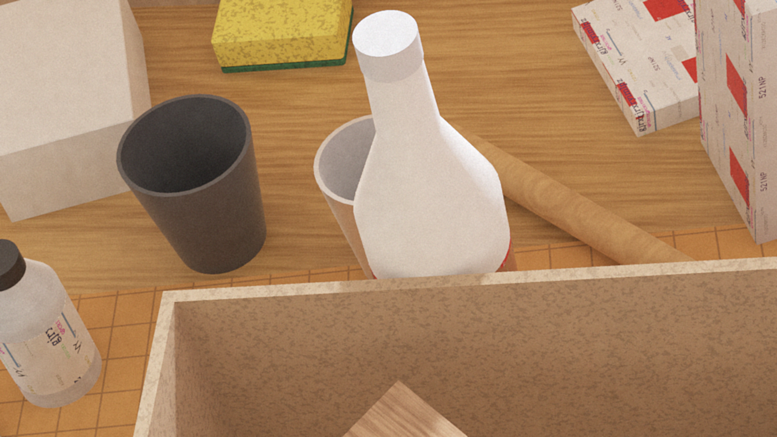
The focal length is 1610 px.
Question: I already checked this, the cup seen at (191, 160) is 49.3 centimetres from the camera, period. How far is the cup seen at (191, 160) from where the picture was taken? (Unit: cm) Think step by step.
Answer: Depth = 49.3 cm (from the question)
No estimate is needed, so the answer is 49.3 cm.
